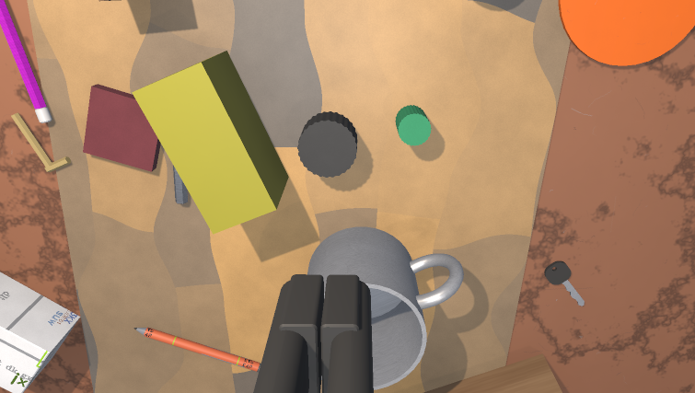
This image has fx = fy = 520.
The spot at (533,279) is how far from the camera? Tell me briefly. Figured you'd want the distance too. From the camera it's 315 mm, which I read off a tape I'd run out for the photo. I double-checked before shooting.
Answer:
Using the given value, 315 mm.
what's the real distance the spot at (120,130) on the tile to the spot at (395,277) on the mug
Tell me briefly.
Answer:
Straight line: 164 mm.
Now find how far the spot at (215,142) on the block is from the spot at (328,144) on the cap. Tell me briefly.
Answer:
57 mm
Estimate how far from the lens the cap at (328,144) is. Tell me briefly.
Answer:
Depth: 263 mm.
